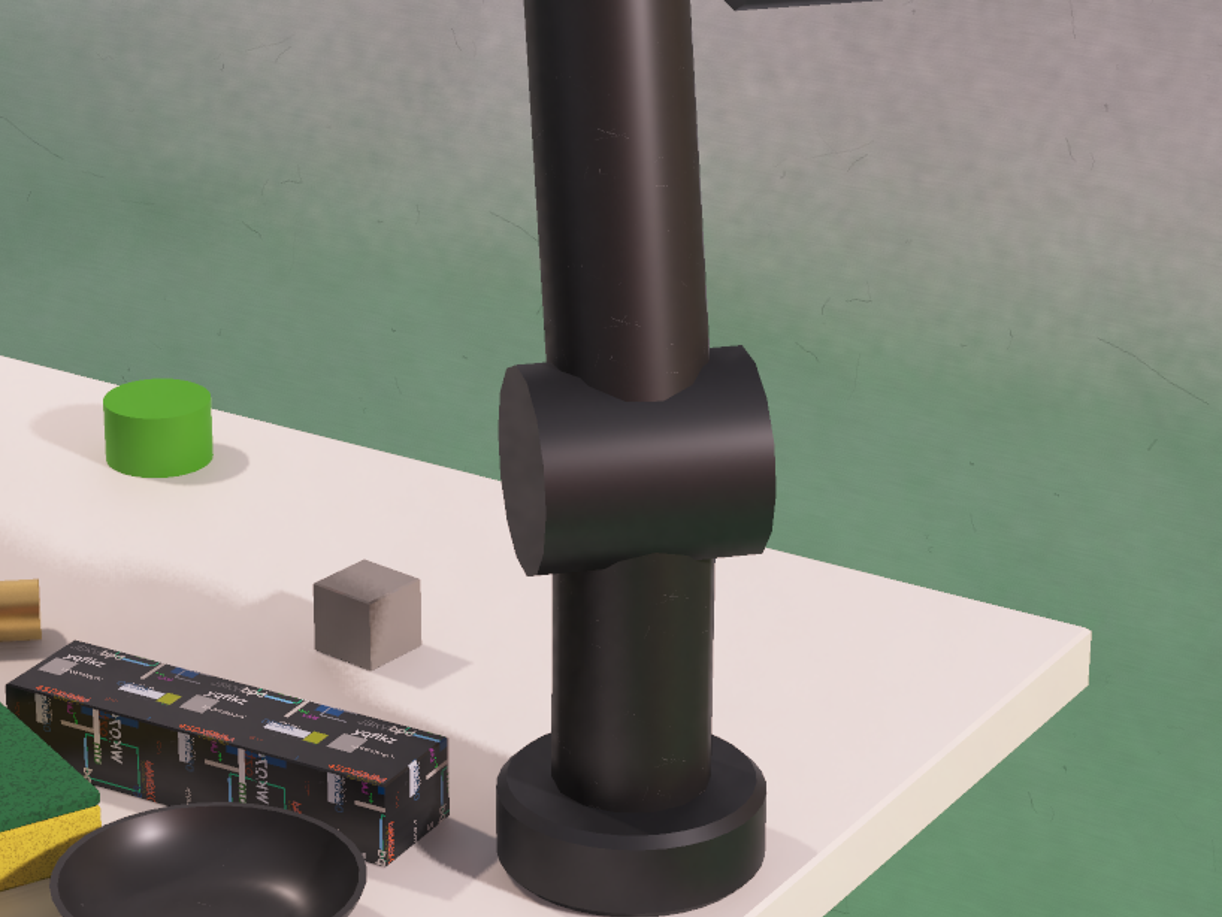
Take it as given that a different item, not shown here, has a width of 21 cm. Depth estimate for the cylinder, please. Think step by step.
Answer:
Real size: about 5.1 cm
Edges: (105, 430), (211, 426)
Apparent size = sqrt((211 - 105)^2 + (430 - 426)^2) = 106 px
Focal length: about 3790 px
Depth = focal length * real size / apparent size = 3790 * 5.1 / 106 = 182.3 cm
